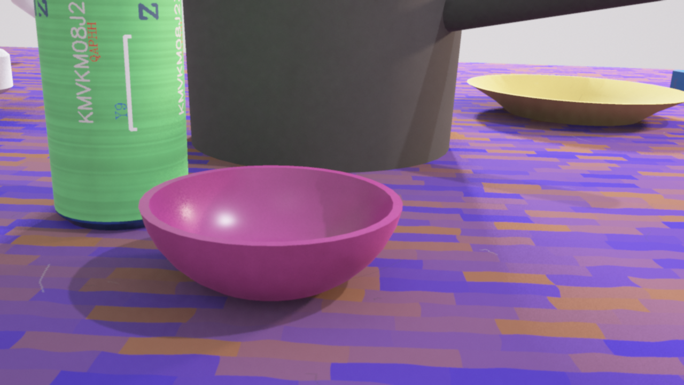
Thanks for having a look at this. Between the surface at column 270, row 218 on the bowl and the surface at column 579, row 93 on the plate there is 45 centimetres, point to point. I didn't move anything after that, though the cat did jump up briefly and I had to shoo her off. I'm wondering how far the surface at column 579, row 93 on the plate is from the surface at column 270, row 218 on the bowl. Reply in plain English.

From the surface at column 270, row 218 on the bowl to the surface at column 579, row 93 on the plate it is 45 centimetres.

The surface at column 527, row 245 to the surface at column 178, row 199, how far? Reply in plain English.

The distance from the surface at column 527, row 245 to the surface at column 178, row 199 is 13.1 centimetres.

